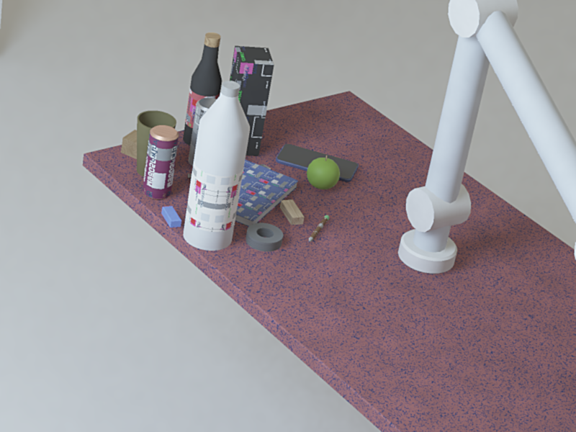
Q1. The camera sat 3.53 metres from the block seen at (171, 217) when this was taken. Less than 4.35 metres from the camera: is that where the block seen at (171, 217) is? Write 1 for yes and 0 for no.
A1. 1

